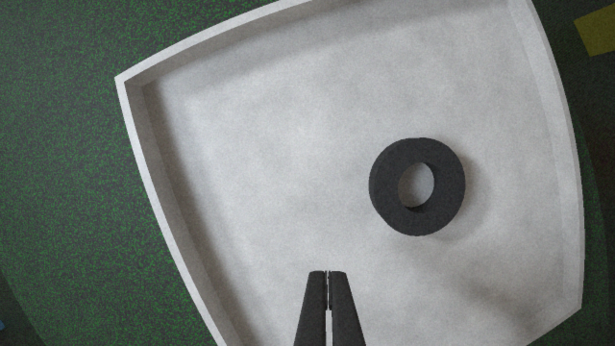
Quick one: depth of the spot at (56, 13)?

18.9 cm.

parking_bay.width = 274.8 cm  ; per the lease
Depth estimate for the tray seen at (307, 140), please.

19.4 cm.

